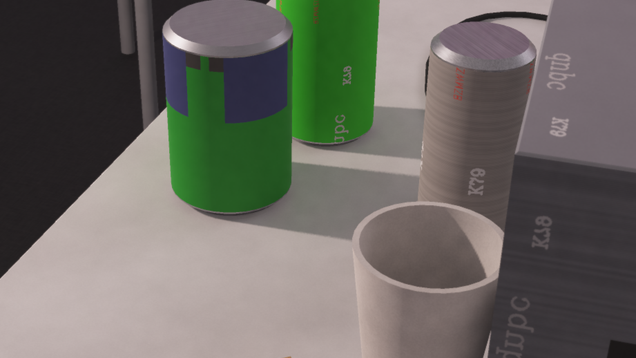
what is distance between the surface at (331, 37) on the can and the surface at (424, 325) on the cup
0.273 m.
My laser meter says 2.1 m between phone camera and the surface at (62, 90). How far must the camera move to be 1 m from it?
1.1 m.
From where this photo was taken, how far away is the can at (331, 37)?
0.68 m.
